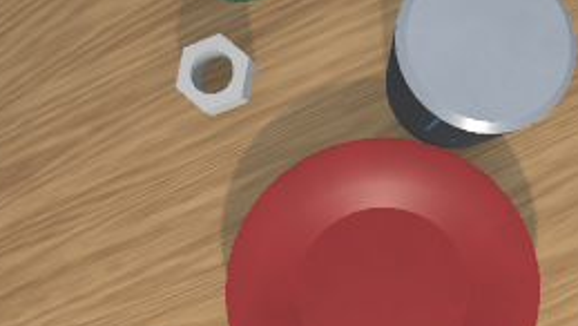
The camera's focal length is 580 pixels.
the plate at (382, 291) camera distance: 31.6 centimeters
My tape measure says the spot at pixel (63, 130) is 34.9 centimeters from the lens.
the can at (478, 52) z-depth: 21 centimeters
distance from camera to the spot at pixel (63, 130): 34.9 centimeters
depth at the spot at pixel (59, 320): 34.6 centimeters
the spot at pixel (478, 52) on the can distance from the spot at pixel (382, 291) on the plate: 15.7 centimeters
